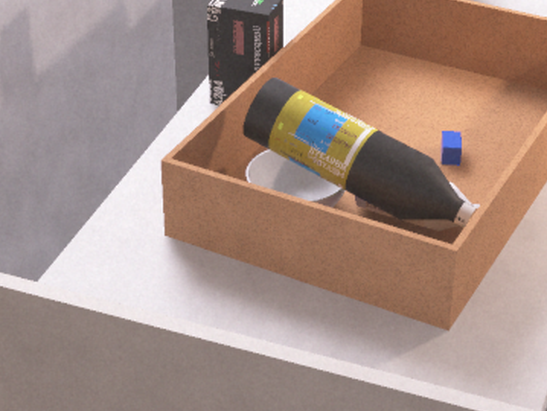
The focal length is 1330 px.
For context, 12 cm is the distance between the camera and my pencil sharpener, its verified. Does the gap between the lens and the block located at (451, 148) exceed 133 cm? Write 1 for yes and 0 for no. 1
